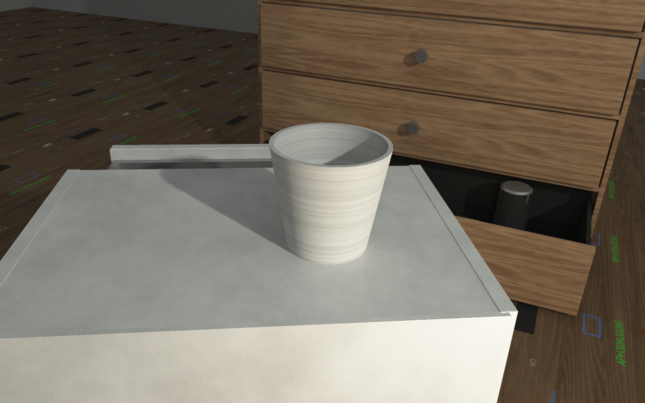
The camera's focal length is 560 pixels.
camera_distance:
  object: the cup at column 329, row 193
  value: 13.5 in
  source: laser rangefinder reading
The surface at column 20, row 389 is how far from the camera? 12.5 in
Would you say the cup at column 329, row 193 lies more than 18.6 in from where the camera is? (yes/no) no
